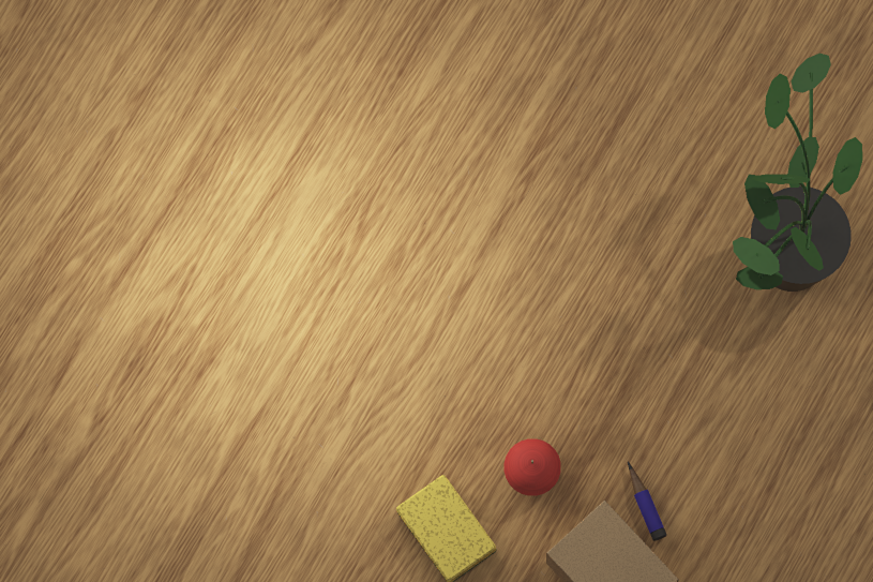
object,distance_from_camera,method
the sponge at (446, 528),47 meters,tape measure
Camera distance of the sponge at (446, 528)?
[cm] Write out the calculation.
47 meters can't be right, so I'll go by the picture.
Real size ≈ 10.6 cm
Edge pixels: (418, 491), (473, 566)
Size in pixels = √((473 − 418)² + (566 − 491)²) = 93 px
Focal length ≈ 2460 px
Distance from the camera = focal length × real size ÷ size in pixels = 2460 × 10.6 ÷ 93 = 280.4 cm
